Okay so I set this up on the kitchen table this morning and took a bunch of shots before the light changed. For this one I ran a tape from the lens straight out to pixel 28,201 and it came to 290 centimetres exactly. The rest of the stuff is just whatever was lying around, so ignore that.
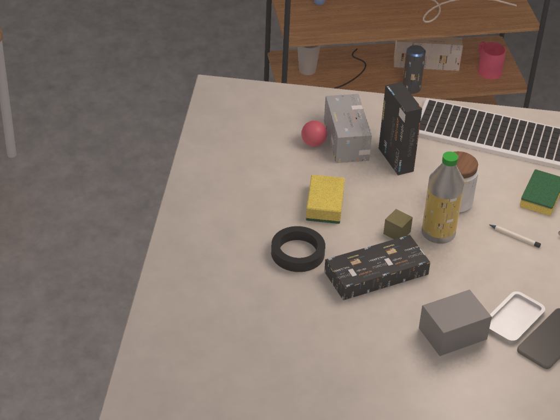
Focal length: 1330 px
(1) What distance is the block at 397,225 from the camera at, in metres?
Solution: 1.94 m.
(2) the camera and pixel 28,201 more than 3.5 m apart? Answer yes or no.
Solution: No.
